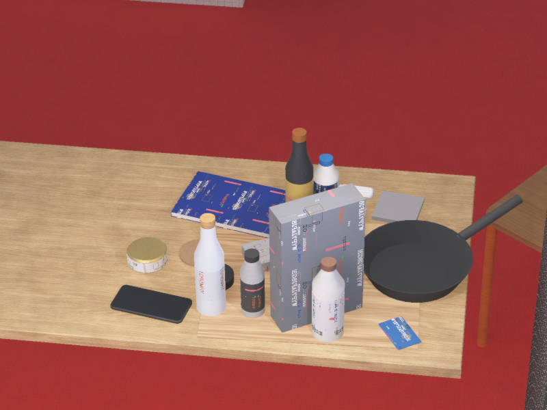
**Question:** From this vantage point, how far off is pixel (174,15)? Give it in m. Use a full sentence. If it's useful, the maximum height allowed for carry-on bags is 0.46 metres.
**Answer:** The camera is separated from pixel (174,15) by 6.16m.

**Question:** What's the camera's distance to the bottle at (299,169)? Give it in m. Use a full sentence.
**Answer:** The camera sees the bottle at (299,169) at a depth of 3.63m.

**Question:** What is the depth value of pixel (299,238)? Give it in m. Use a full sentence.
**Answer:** The distance from the camera to pixel (299,238) is 3.33m.

